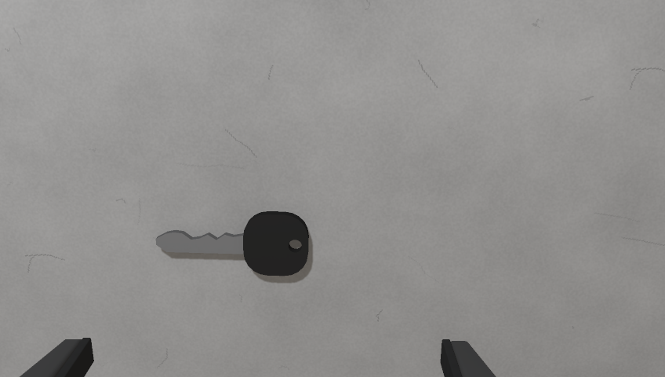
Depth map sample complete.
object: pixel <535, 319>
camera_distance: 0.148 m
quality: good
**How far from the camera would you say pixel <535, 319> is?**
0.148 m

